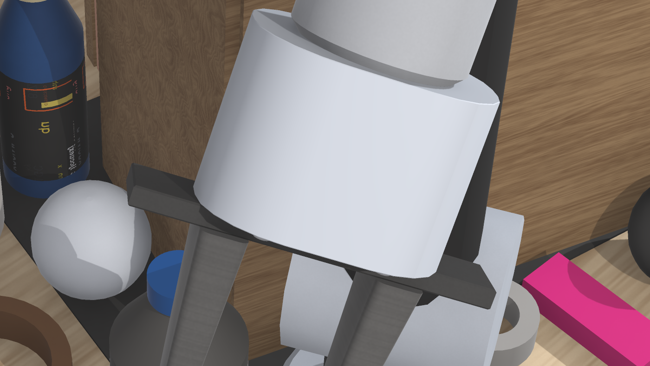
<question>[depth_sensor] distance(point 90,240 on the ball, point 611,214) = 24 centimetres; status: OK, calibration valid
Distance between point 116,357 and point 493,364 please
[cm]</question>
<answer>18.7</answer>
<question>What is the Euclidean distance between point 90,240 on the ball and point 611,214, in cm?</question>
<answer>24</answer>
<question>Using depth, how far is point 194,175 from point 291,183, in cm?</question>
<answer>37.6</answer>
